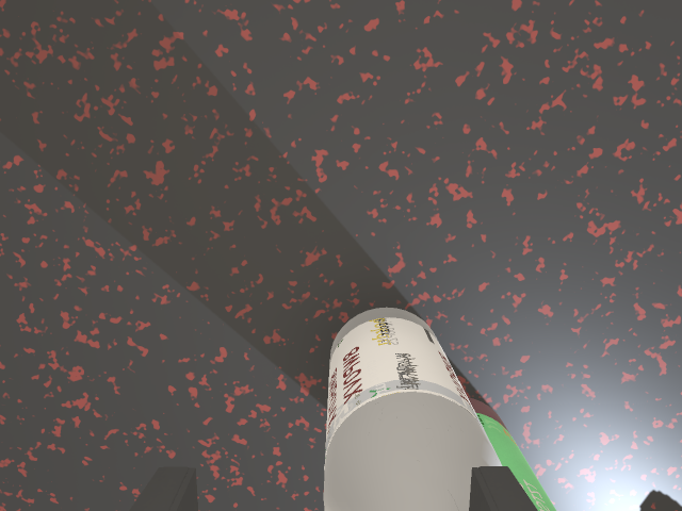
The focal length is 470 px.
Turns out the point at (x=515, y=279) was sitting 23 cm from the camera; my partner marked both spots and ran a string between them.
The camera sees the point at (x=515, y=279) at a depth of 23 cm.
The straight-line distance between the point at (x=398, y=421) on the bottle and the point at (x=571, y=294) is 14 cm.
